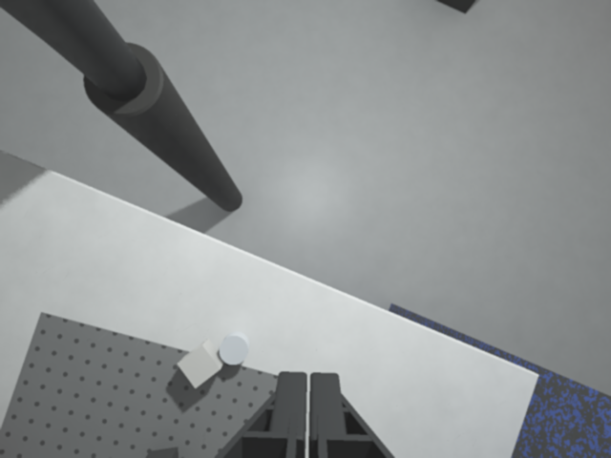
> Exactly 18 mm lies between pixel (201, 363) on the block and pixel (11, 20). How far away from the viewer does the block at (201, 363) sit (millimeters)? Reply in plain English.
Roughly 388 mm.
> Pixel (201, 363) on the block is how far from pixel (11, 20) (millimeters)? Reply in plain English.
18 mm can't be right. It looks like about 1595 mm.
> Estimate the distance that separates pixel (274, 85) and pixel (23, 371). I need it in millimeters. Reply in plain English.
About 1197 mm.
